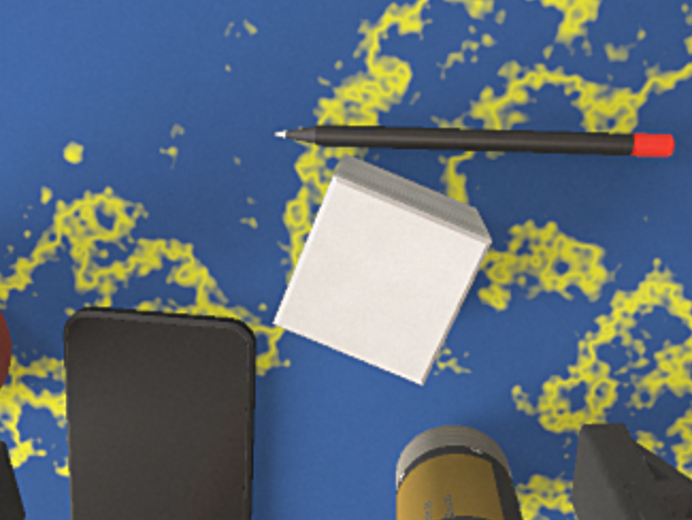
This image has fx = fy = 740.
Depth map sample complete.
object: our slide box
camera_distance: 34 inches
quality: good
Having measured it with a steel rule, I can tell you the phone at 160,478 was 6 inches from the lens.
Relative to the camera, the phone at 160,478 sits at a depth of 6 inches.
